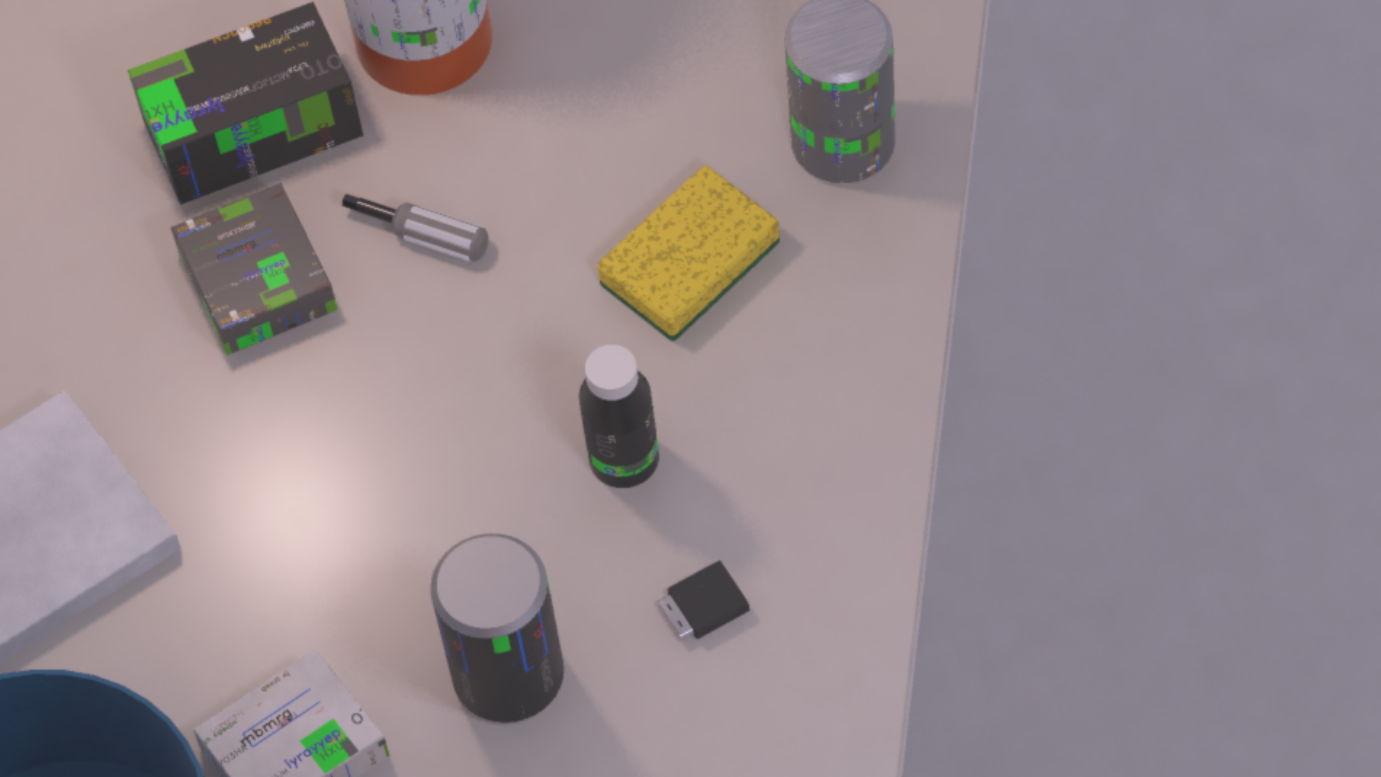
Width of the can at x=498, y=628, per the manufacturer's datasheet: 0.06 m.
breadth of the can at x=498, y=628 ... 0.06 m
